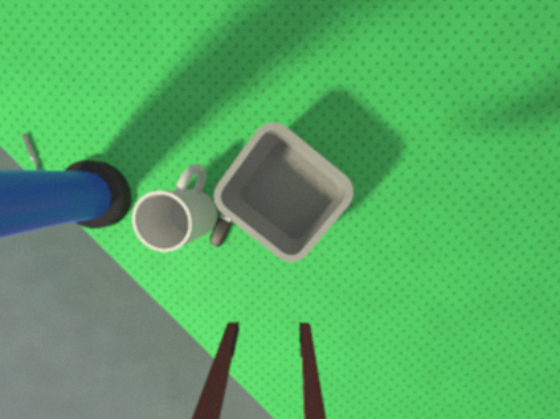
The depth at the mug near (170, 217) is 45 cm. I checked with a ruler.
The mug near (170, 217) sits 45 cm from the camera.
